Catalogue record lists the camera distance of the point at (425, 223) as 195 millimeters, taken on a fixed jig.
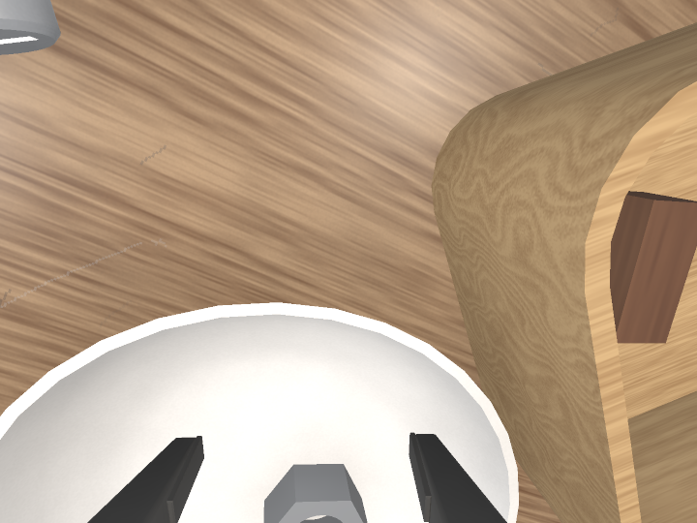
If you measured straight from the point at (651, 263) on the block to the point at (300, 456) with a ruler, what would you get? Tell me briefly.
180 millimeters

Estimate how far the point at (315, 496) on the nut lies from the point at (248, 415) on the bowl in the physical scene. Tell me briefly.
47 millimeters

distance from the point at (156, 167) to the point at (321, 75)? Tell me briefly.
74 millimeters

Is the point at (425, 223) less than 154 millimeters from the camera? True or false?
False.

